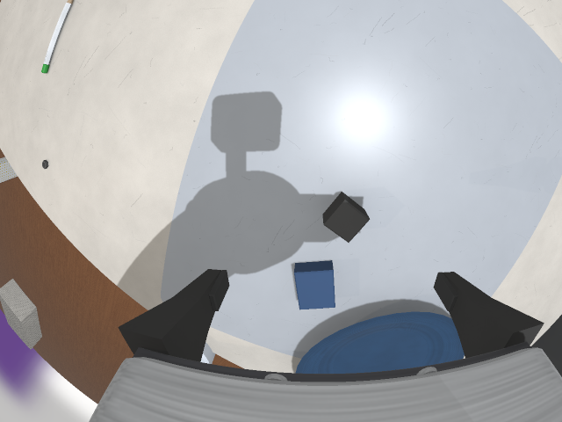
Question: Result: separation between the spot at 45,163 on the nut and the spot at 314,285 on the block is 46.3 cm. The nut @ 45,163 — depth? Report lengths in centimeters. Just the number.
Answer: 29.9

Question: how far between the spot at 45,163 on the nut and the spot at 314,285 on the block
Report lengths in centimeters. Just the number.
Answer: 46.3

